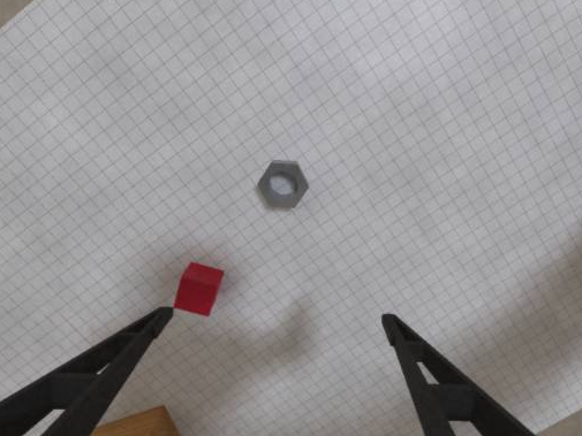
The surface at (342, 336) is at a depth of 31.4 cm.
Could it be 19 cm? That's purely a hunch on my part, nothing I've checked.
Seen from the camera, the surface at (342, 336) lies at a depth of 31.4 cm.
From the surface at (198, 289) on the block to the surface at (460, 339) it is 22.5 cm.
